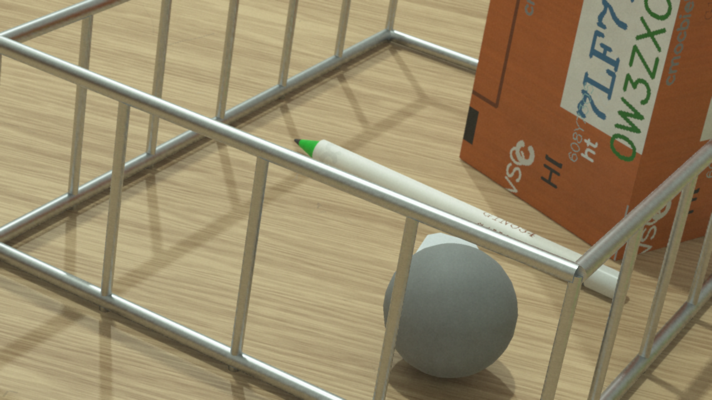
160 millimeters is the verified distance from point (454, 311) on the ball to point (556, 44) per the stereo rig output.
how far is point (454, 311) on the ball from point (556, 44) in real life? 160 millimeters.
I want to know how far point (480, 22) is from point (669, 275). 318 millimeters.
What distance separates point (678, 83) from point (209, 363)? 205 millimeters.
